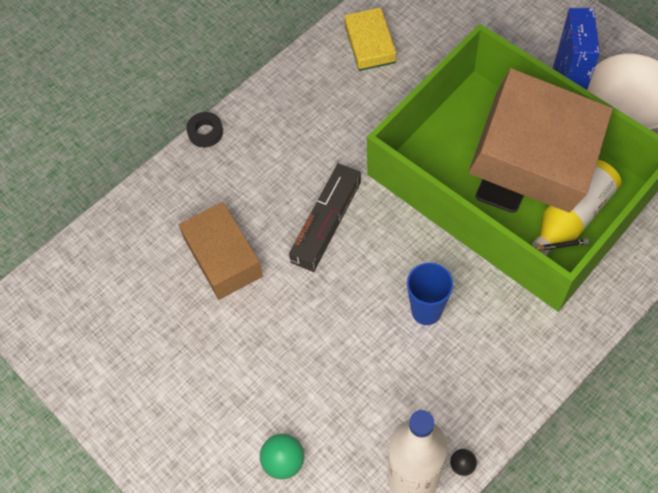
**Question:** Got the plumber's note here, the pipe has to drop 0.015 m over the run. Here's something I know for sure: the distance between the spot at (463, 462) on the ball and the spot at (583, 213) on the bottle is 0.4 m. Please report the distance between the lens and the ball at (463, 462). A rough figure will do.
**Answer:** Roughly 1.2 m.

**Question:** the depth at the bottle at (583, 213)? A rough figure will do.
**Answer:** Roughly 1.4 m.

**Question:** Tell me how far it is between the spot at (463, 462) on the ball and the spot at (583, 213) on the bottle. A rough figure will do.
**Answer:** 0.4 m.

